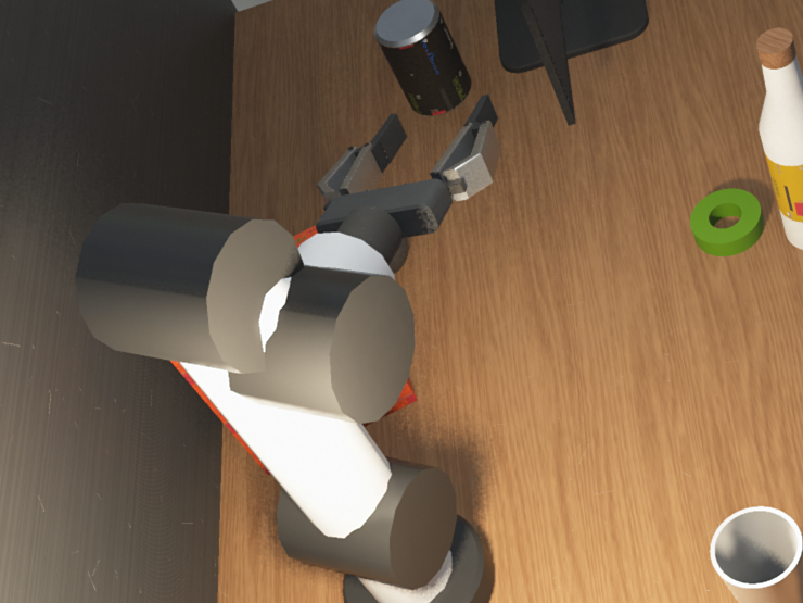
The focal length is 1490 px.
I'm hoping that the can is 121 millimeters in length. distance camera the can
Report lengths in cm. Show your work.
Physical size: about 12.6 cm
Opposite edges: (396, 2), (450, 110)
Apparent size = sqrt((450 - 396)^2 + (110 - 2)^2) = 121 px
Distance = focal length * physical size / apparent size = 1490 * 12.6 / 121 = 155.2 cm
